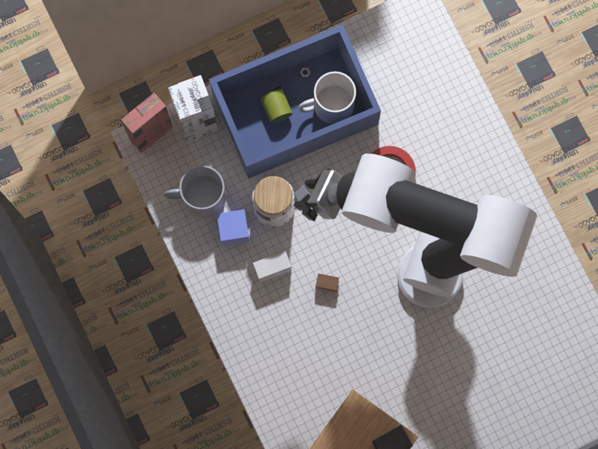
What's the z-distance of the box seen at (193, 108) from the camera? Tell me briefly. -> Close to 3.41 metres.
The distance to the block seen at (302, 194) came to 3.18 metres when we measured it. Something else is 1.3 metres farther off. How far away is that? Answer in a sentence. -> That would be 4.48 metres.
